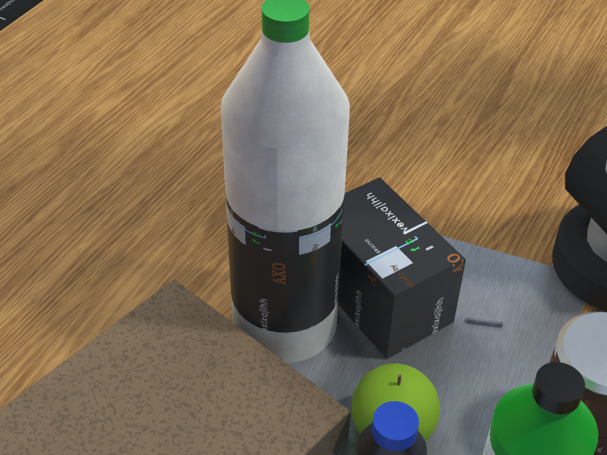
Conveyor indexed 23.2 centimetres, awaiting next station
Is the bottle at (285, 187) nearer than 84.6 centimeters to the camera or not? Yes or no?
yes

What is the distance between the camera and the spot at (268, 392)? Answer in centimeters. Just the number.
76.1

